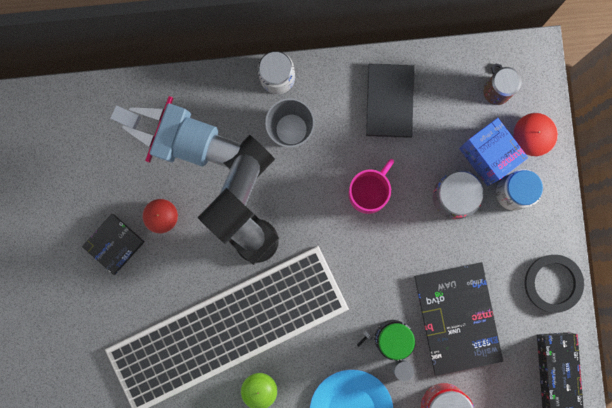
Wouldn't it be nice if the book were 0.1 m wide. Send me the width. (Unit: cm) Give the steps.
Distance from the camera ≈ 237.8 cm
Opposite edges: (424, 325), (493, 311)
Size in the image = √((493 − 424)² + (325 − 311)²) = 70 px
Focal length ≈ 1290 px
True size = distance from the camera × size in the image ÷ focal length = 237.8 × 70 ÷ 1290 = 12.9 cm
